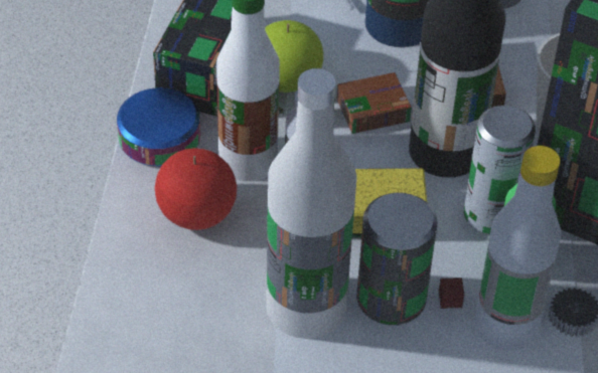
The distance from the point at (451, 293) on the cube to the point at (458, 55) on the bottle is 0.2 m.
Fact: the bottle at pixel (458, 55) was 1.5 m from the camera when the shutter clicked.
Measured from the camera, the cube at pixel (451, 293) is 1.5 m away.
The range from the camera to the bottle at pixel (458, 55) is 1.5 m.
